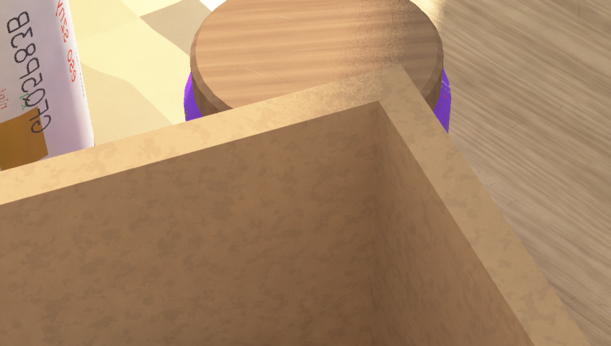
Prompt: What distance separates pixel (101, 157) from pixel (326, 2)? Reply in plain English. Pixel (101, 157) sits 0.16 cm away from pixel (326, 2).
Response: I think there's been a mix-up: it looks like 13.6 cm, not 0.16 cm.

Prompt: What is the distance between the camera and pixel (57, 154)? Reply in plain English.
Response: The camera is 46.7 cm from pixel (57, 154).

